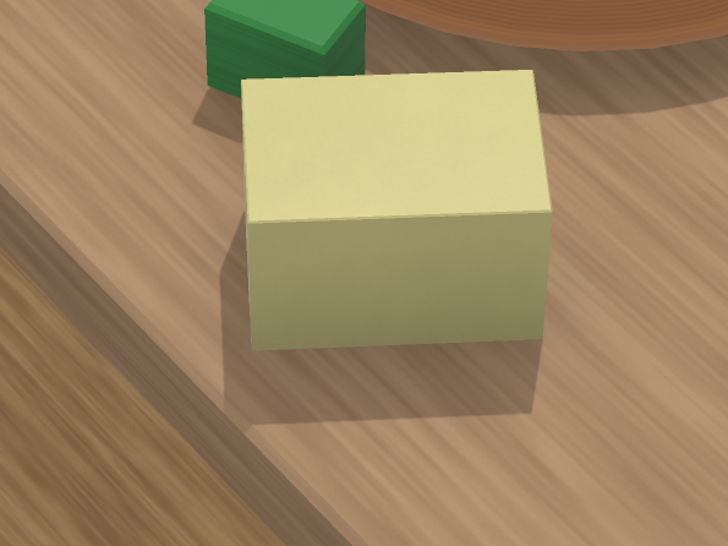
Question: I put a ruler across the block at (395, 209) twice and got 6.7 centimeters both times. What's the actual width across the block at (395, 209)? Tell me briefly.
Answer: 6.7 centimeters wide.

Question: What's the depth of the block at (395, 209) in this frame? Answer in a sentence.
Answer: The depth is 68.1 centimeters.

